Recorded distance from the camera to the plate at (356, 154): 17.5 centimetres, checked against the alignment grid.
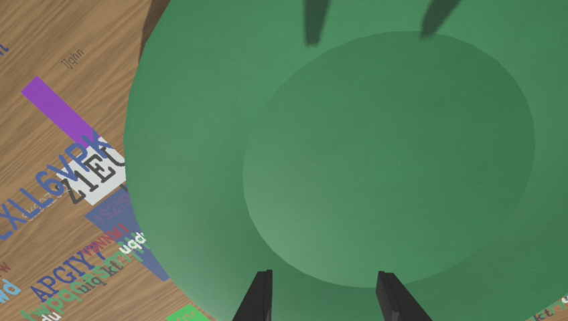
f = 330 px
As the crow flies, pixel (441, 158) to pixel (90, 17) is 18.3 centimetres.
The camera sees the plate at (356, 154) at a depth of 17.5 centimetres.
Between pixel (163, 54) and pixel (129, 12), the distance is 2.8 centimetres.
